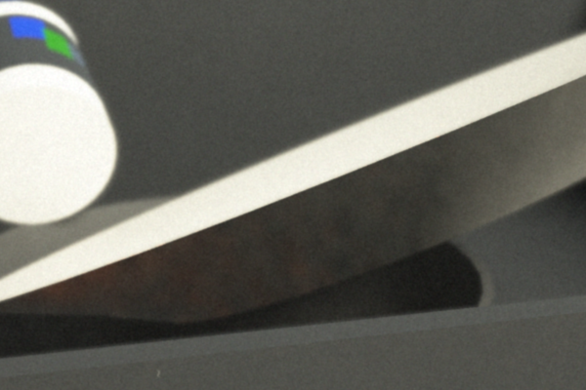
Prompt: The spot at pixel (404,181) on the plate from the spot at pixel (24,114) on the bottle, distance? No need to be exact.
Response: 19 cm.

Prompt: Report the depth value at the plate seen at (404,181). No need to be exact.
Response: 21 cm.

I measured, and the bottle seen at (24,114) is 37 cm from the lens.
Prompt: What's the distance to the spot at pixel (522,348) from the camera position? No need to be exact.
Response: 15 cm.

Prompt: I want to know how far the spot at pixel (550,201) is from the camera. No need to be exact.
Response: 60 cm.

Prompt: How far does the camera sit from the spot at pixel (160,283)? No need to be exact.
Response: 24 cm.

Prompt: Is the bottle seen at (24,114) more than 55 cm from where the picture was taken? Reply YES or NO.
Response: NO.

